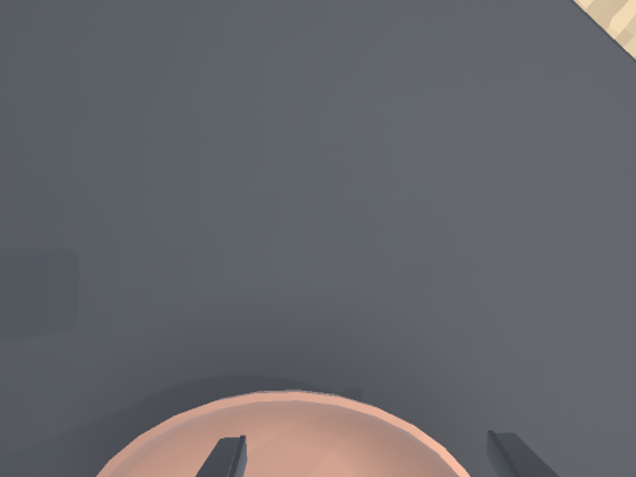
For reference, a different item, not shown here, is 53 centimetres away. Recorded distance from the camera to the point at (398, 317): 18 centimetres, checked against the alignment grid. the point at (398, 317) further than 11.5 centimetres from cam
Yep
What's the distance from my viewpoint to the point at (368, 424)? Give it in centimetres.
17.3 centimetres
